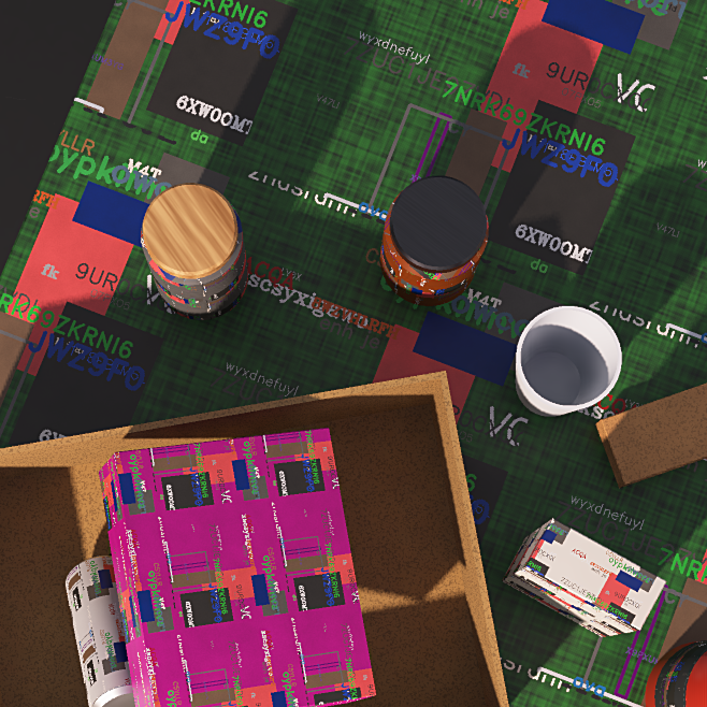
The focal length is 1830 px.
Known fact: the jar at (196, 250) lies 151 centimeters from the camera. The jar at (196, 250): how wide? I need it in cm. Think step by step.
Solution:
Distance: about 151.0 cm (as stated)
Edge pixels: (149, 266), (242, 235)
Size in the image = sqrt((242 - 149)^2 + (266 - 235)^2) = 98 px
Physical size = distance * size in the image / focal length = 151.0 * 98 / 1830 = 8.1 cm
